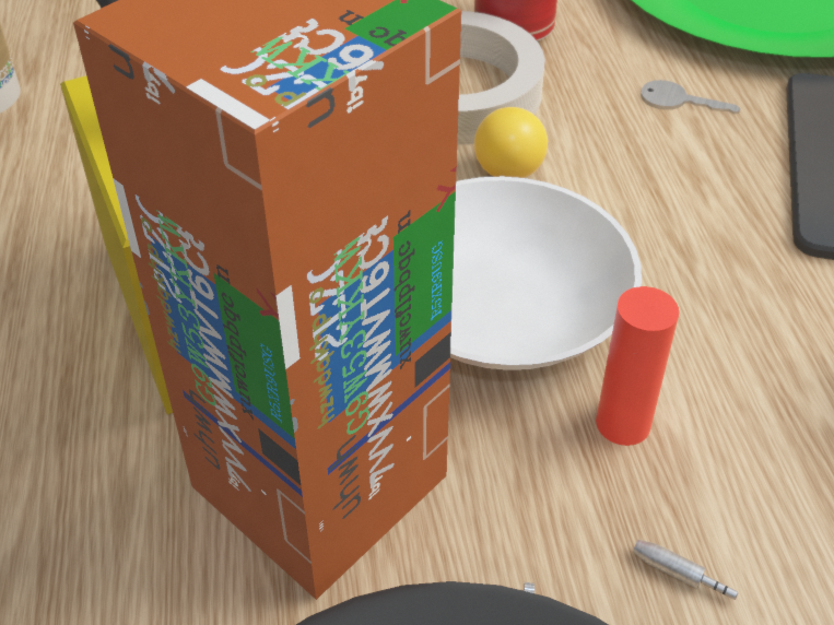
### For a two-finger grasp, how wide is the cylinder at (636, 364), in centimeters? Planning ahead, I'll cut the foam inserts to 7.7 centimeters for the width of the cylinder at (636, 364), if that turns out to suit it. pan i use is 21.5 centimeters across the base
2.3

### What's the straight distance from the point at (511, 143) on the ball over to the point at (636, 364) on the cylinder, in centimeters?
17.3

